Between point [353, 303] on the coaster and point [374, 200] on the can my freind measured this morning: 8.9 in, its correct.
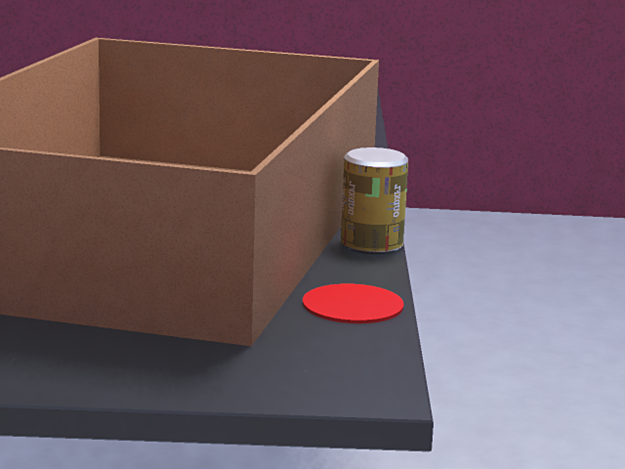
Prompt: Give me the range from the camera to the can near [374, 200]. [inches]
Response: 76.9 in

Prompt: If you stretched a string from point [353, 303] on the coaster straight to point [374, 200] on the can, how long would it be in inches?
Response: 8.9 in

